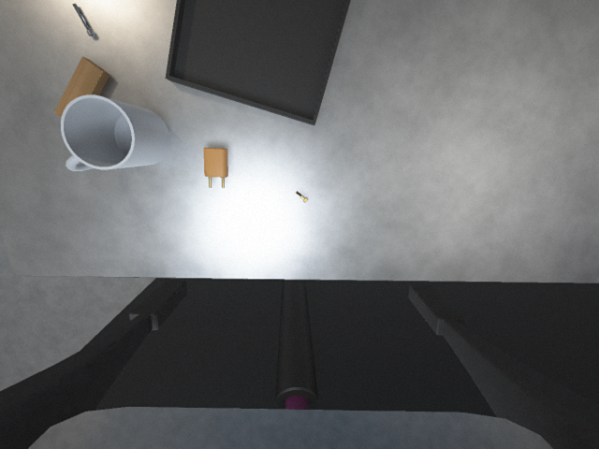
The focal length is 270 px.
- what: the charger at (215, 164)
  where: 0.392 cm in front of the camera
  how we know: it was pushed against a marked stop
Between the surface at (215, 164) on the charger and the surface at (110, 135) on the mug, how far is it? That's roughly 0.149 metres.
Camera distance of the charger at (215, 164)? That 0.392 cm doesn't fit this picture. I'd estimate 0.392 metres.
